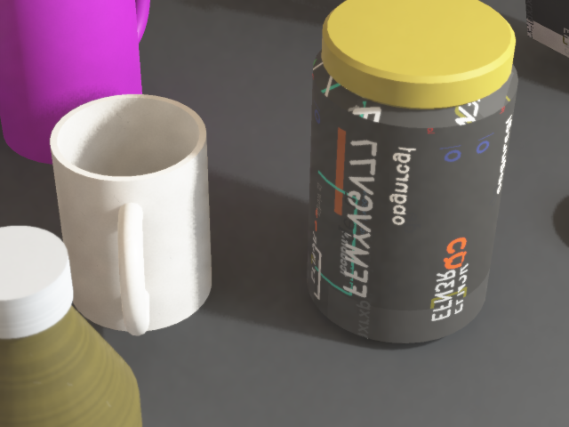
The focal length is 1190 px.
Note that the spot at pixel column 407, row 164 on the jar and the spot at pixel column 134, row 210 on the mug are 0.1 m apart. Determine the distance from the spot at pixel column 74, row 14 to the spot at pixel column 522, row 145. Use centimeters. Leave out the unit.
22.4

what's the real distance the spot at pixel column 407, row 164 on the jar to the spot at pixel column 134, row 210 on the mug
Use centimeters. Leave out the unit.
10

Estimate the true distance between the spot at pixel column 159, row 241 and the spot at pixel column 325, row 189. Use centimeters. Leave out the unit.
6.6

